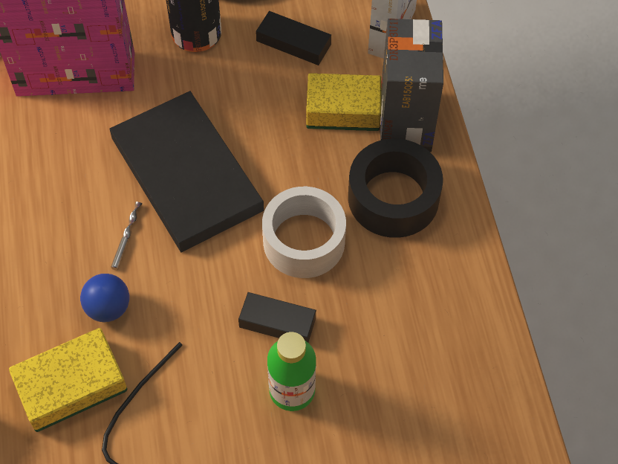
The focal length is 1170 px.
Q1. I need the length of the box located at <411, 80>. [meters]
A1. Along its longest axis, the box located at <411, 80> measures 0.15 m.

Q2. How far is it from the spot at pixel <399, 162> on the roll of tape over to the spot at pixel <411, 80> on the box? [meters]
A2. From the spot at pixel <399, 162> on the roll of tape to the spot at pixel <411, 80> on the box it is 0.13 m.

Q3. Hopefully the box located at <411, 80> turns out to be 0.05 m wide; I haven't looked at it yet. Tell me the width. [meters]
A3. The width of the box located at <411, 80> is 0.07 m.

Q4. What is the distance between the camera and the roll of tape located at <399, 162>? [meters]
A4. The depth at the roll of tape located at <399, 162> is 1.47 m.

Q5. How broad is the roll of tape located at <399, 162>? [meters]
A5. Measured across, the roll of tape located at <399, 162> comes to 0.11 m.

